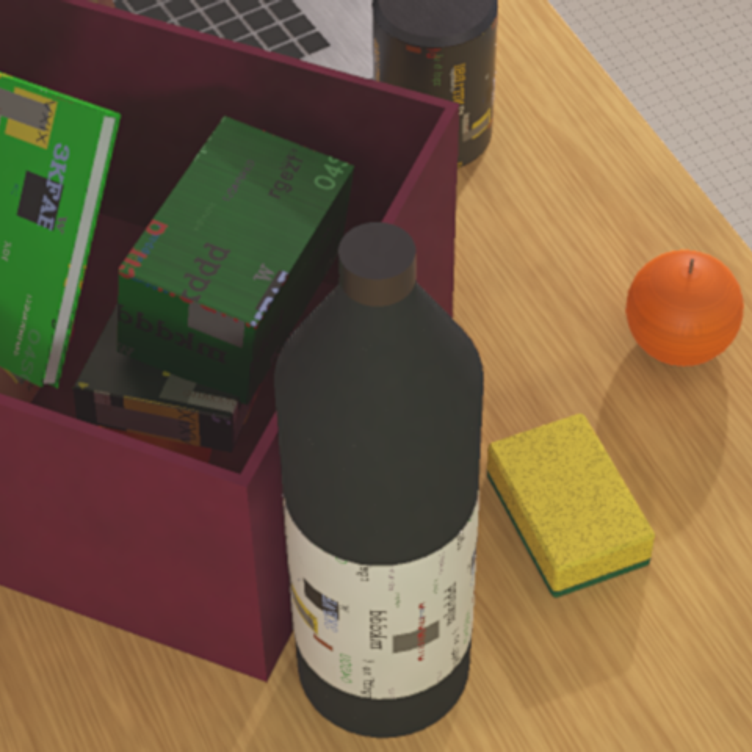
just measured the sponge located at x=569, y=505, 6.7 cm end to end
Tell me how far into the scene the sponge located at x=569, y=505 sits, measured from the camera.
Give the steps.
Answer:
True size = 6.7 cm, as given
Edge pixels: (529, 429), (610, 578)
Size in pixels = √((610 − 529)² + (578 − 429)²) = 170 px
Focal length ≈ 2030 px
Depth = focal length × true size / size in pixels = 2030 × 6.7 / 170 = 80.0 cm
